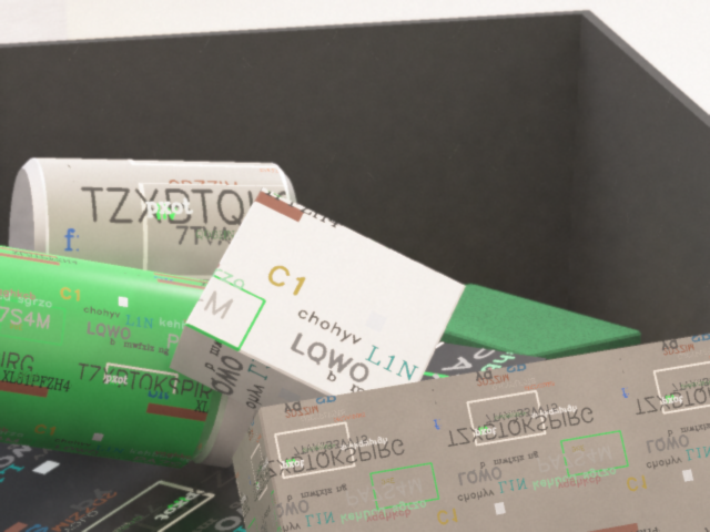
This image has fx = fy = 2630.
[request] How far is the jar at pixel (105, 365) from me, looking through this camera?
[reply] About 37.5 in.
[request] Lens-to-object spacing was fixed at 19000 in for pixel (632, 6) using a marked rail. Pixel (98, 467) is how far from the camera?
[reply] About 41.3 in.
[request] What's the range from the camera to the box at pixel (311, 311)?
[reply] I'd estimate 37.2 in.
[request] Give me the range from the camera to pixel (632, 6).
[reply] I think there's been a mix-up: it looks like 157.9 in, not 19000 in.
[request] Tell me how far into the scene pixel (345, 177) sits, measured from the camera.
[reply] Roughly 49.8 in.
